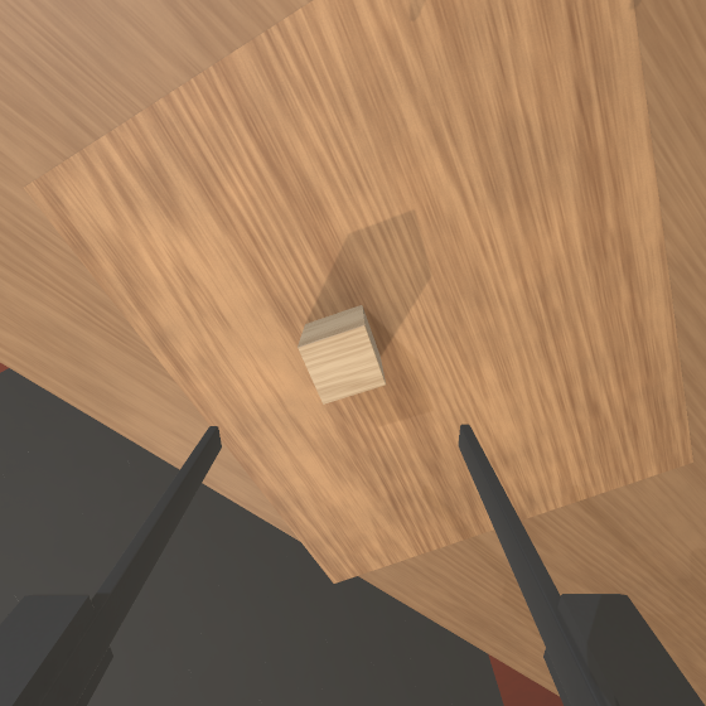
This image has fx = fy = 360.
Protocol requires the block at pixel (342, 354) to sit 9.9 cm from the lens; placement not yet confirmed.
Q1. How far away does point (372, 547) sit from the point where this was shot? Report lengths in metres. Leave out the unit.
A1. 0.351

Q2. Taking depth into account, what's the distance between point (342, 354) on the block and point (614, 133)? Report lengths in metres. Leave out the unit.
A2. 0.208

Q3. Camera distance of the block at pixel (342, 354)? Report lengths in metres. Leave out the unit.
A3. 0.22

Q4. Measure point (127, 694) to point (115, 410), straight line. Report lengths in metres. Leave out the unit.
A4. 0.4

